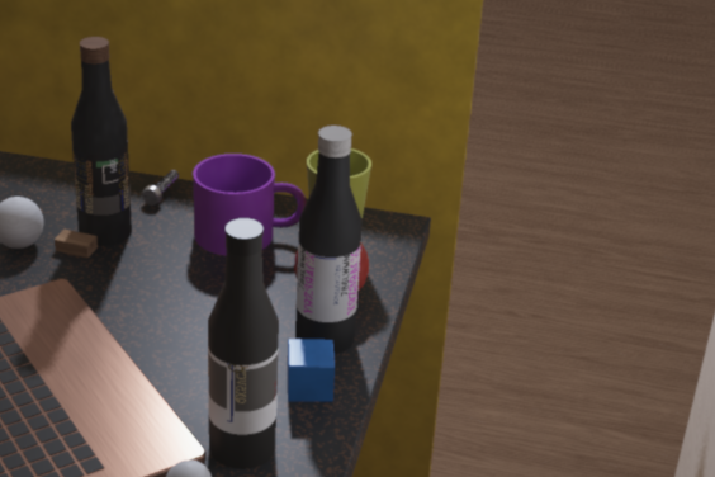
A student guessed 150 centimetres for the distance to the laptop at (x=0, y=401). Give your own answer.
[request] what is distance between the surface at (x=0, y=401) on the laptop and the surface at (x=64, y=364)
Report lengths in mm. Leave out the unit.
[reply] 77
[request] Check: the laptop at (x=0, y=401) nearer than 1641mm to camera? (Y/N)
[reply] Y
